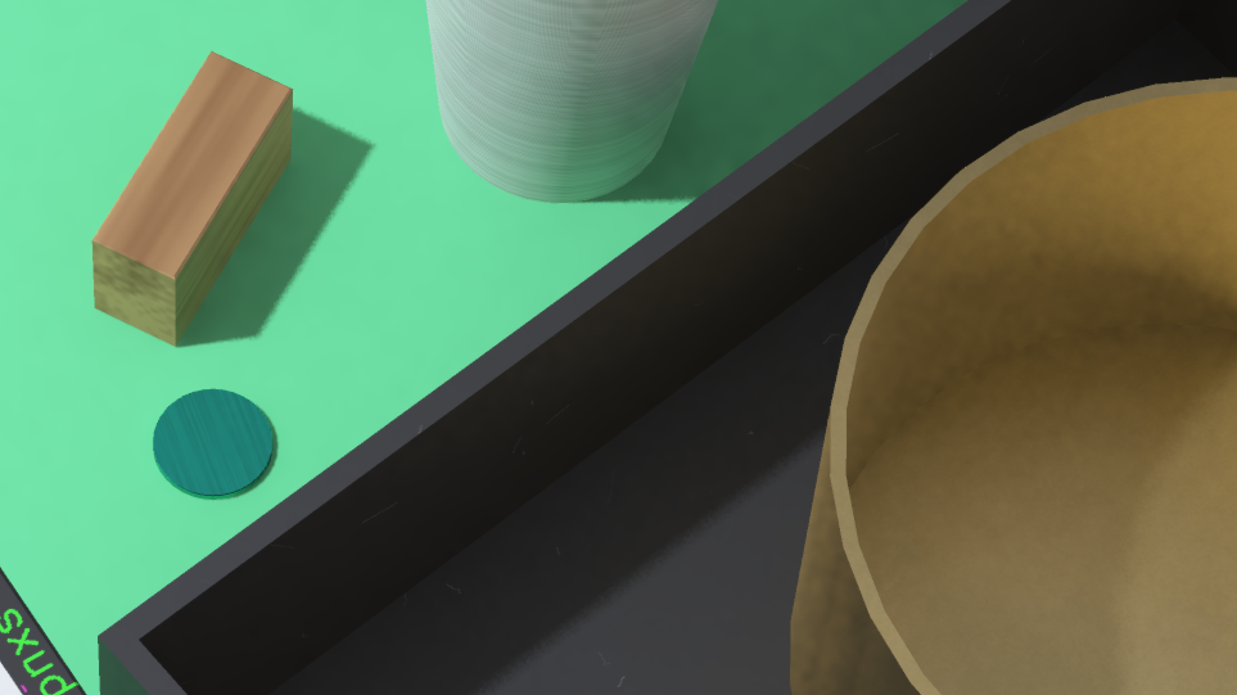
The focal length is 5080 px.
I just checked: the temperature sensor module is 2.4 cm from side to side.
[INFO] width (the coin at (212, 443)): 2.5 cm
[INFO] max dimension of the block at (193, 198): 5.9 cm
